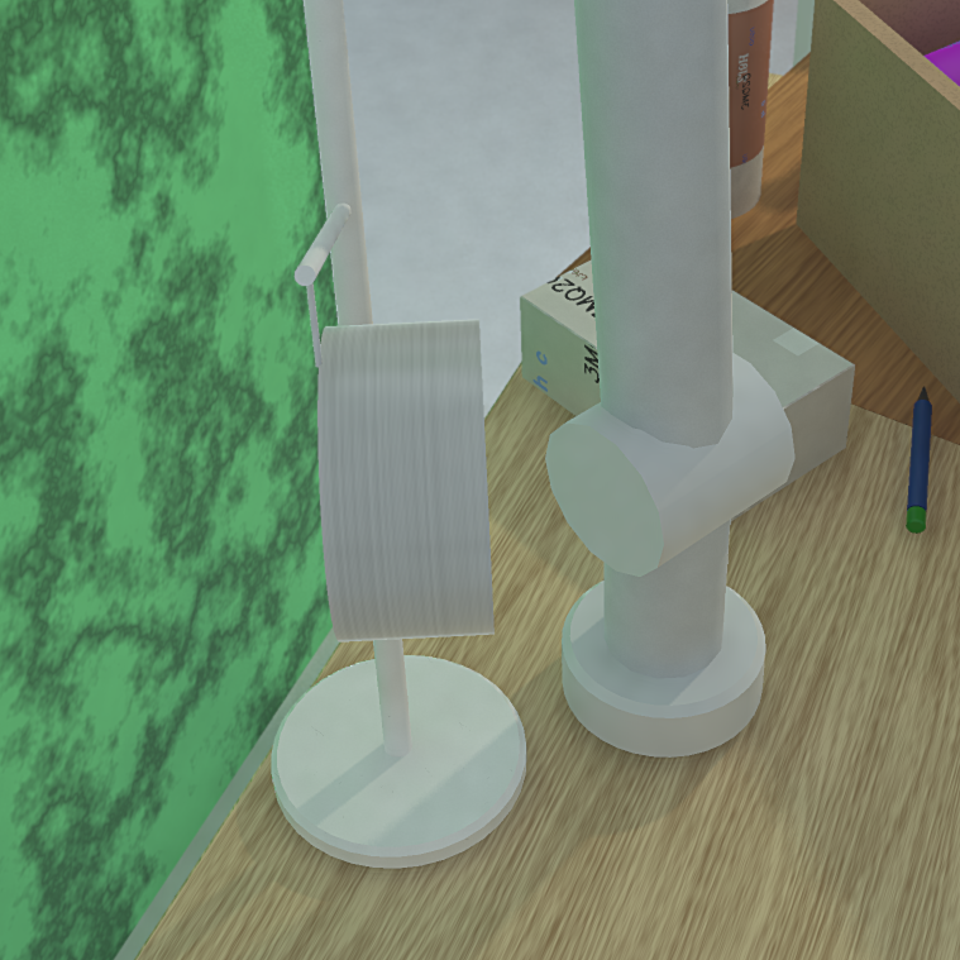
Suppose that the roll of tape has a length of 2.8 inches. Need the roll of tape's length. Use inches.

2.8 inches

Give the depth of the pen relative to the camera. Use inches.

28.8 inches

